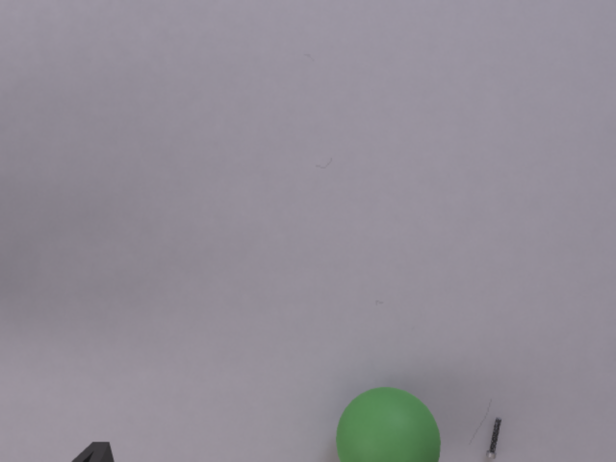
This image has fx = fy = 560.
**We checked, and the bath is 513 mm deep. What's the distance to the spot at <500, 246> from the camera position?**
Measured from the camera, the spot at <500, 246> is 269 mm away.

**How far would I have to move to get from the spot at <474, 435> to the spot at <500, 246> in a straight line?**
A straight line from the spot at <474, 435> to the spot at <500, 246> would be 92 mm long.

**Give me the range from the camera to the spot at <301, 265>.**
The distance from the camera to the spot at <301, 265> is 249 mm.

